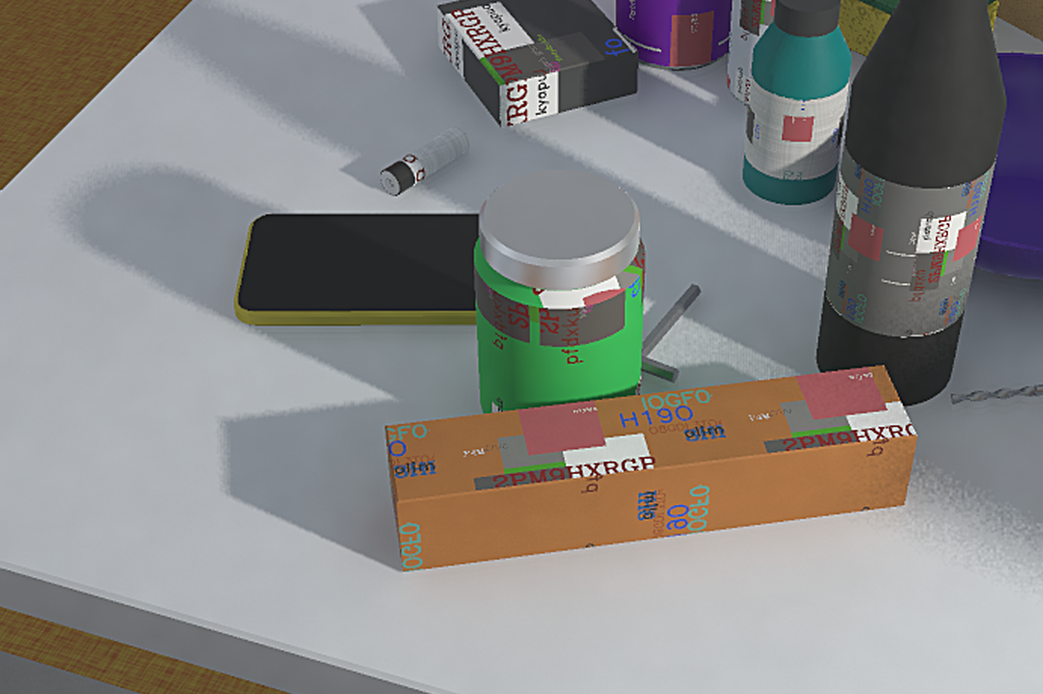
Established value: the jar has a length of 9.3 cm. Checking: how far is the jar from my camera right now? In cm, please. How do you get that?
True size = 9.3 cm (as stated)
Opposite edges: (555, 169), (566, 403)
Apparent size = √((566 − 555)² + (403 − 169)²) = 234 px
Focal length ≈ 1760 px
Distance = focal length × true size / apparent size = 1760 × 9.3 / 234 = 69.9 cm
